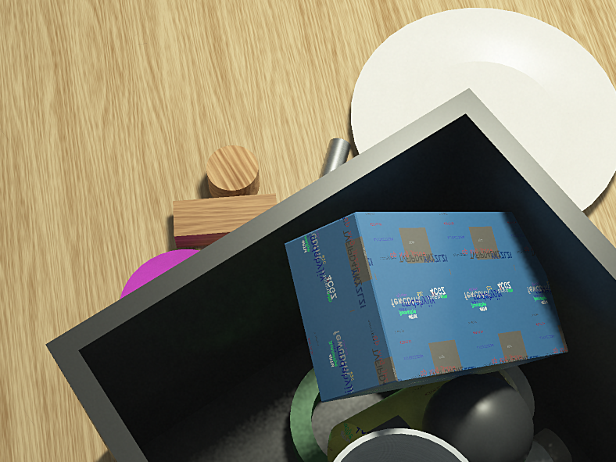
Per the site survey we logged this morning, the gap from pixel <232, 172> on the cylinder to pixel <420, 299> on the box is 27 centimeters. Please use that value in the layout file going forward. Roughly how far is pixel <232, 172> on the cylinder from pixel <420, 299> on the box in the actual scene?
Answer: It comes to 27 centimeters.
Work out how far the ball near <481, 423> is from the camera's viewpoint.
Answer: Depth: 54.6 centimeters.
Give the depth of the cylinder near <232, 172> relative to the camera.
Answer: 75.3 centimeters from the camera.
